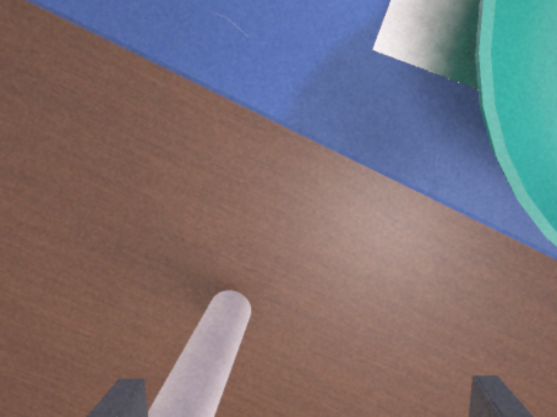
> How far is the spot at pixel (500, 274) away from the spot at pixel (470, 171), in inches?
31.5
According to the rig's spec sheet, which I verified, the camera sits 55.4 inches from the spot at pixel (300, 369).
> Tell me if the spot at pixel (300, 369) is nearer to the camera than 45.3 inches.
No.
